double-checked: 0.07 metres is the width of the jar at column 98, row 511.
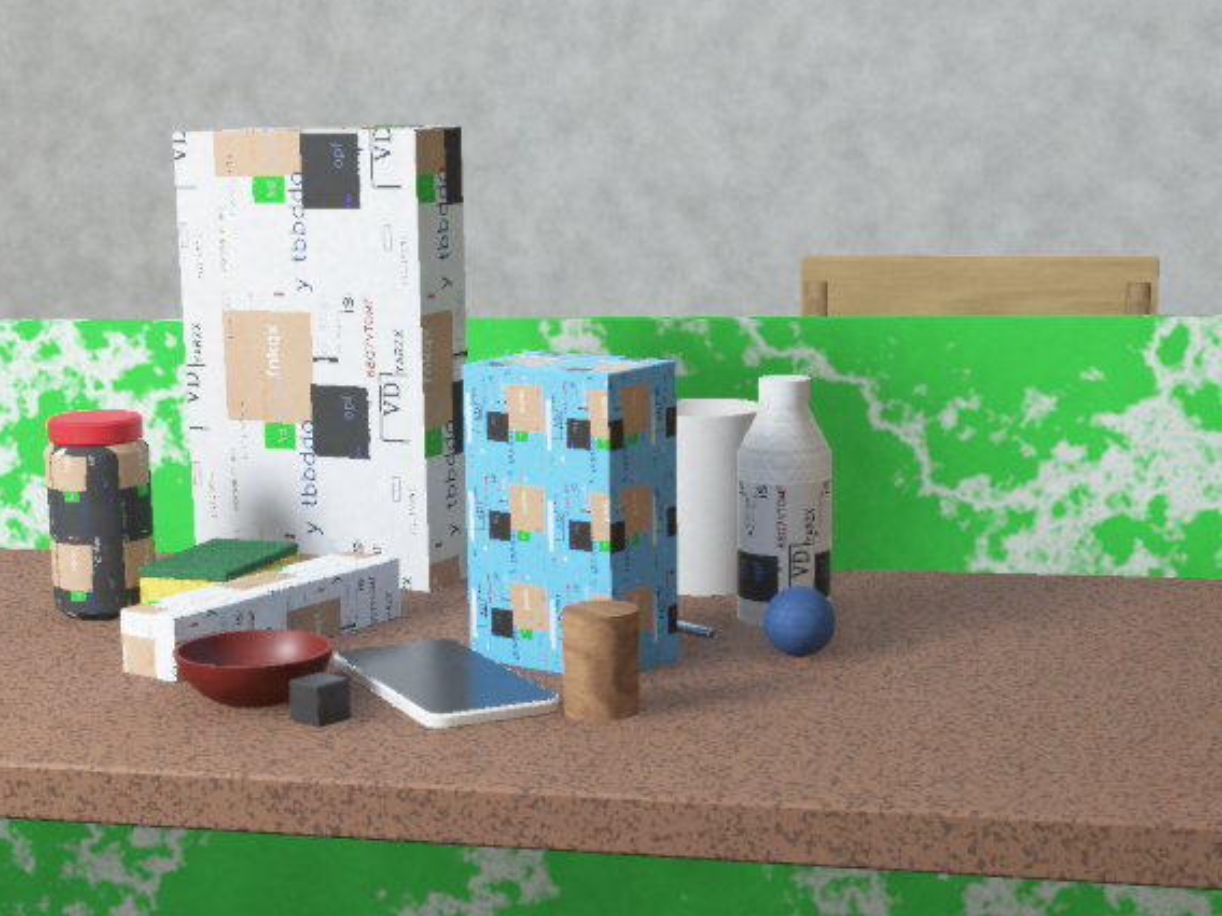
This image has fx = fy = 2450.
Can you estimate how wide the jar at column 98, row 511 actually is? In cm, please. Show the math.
Actual size ≈ 7.0 cm (your figure)
No estimate is needed, so the answer is 7.0 cm.
